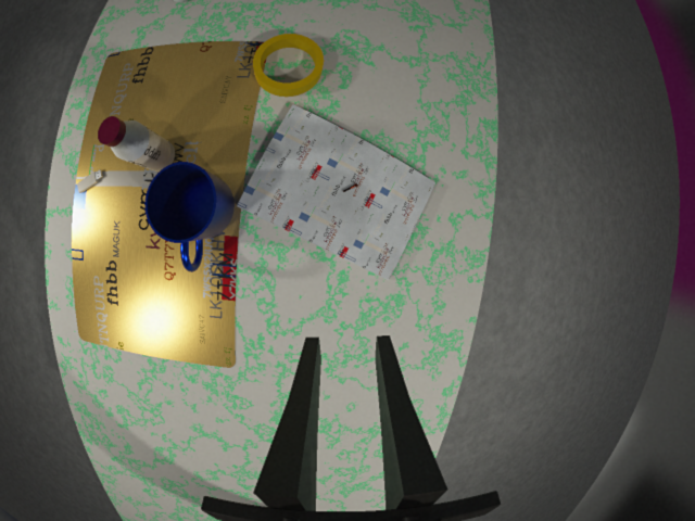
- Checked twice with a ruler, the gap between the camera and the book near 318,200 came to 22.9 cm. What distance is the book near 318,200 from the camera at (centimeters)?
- 22.9 cm
